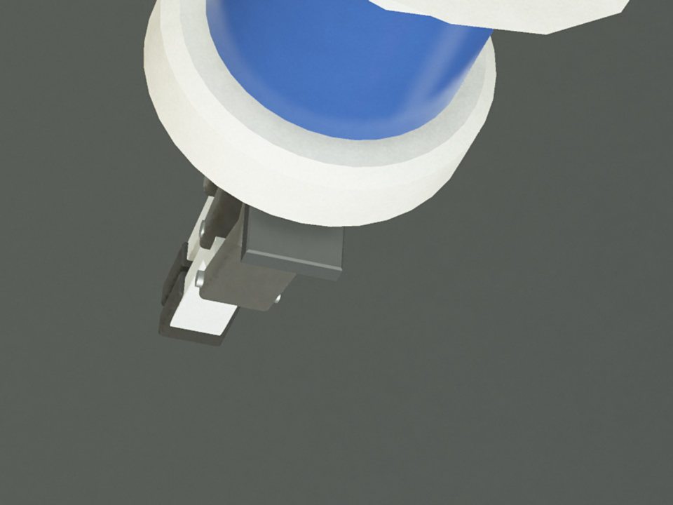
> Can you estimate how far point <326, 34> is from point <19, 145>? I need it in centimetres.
59.6
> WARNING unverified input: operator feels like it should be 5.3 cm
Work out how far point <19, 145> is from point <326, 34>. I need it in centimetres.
59.6
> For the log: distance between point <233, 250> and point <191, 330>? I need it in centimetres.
8.7
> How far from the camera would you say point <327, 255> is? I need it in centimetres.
67.3
